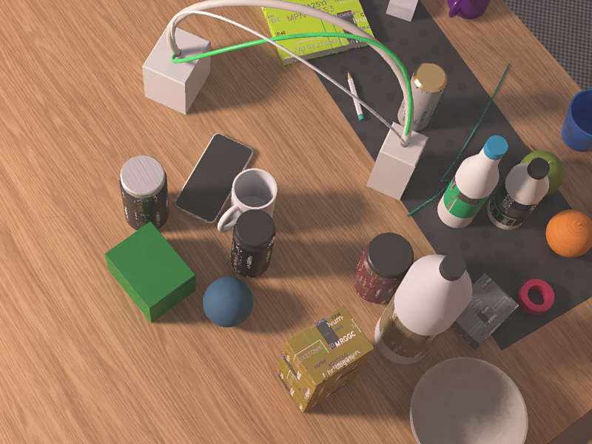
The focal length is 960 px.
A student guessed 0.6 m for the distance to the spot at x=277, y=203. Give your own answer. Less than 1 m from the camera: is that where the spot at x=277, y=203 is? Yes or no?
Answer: No.
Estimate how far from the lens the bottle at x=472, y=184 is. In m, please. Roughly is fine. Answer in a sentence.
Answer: The camera is 1.4 m from the bottle at x=472, y=184.
